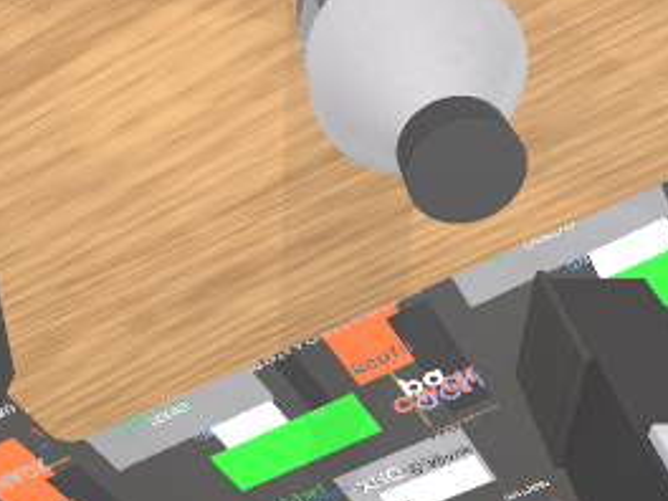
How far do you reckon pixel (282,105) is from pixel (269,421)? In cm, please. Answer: 23.3 centimeters
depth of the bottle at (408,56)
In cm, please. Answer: 19.8 centimeters
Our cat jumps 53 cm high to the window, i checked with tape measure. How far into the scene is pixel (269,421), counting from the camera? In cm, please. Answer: 51.1 centimeters
